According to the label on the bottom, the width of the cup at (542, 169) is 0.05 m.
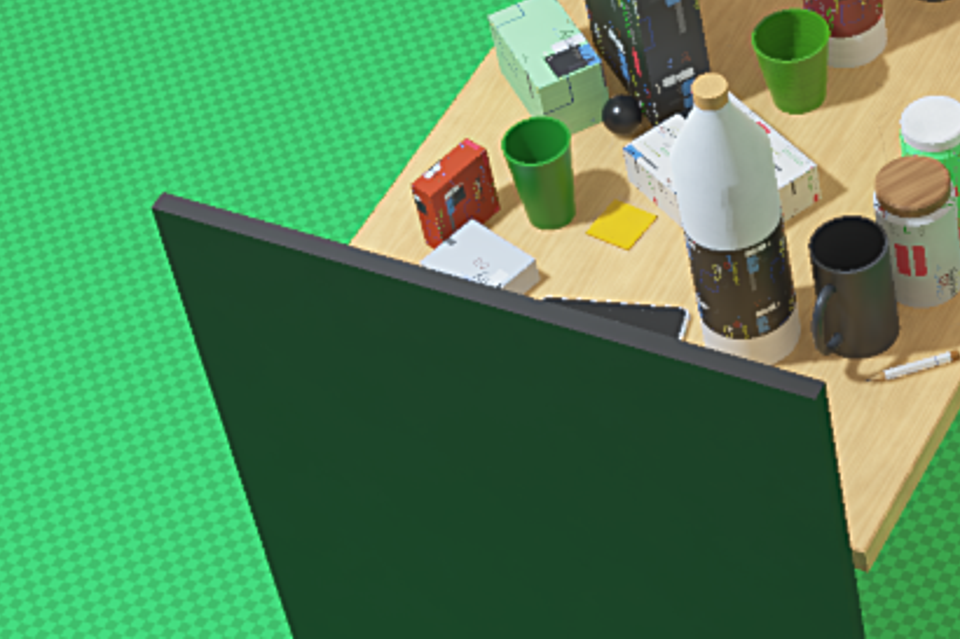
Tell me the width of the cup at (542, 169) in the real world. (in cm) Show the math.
Real size ≈ 5.0 cm (your figure)
There's nothing to calculate: the width is 5.0 cm.
